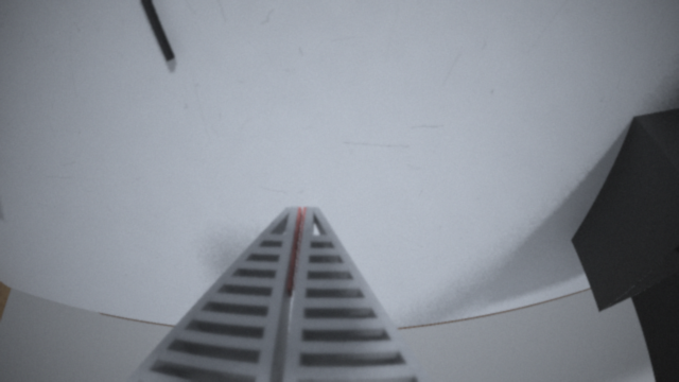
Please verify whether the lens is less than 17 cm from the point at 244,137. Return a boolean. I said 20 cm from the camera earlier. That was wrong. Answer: true
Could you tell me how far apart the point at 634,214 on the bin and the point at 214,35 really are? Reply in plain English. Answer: In the real scene, the point at 634,214 on the bin and the point at 214,35 are separated by 26 cm, point to point.
